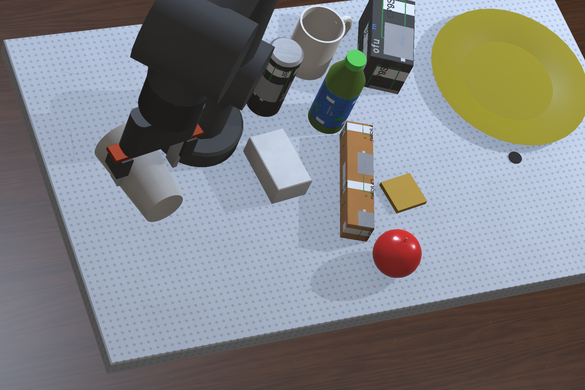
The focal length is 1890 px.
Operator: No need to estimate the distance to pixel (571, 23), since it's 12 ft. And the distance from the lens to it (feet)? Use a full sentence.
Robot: Pixel (571, 23) has a depth from the camera of 12 ft.
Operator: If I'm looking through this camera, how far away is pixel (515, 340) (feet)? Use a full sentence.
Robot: The distance from the camera to pixel (515, 340) is 10.5 ft.
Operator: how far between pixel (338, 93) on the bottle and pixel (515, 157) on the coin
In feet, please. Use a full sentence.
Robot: Taking depth into account, pixel (338, 93) on the bottle and pixel (515, 157) on the coin are 0.9 ft apart.
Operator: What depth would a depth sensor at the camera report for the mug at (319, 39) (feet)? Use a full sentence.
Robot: Measured from the camera, the mug at (319, 39) is 7.9 ft away.
